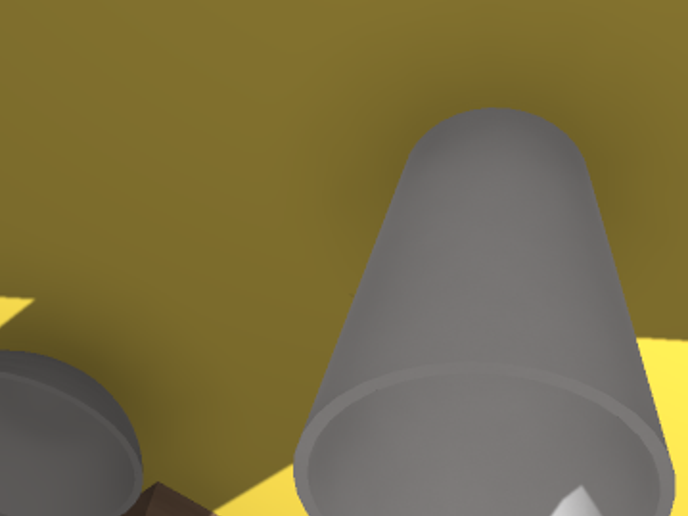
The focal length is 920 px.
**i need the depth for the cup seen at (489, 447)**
9.2 inches

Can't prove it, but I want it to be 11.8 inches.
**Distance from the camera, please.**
9.2 inches

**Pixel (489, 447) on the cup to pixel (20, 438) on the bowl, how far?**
8.5 inches

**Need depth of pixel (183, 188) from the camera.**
11.3 inches

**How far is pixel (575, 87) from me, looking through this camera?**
9.6 inches

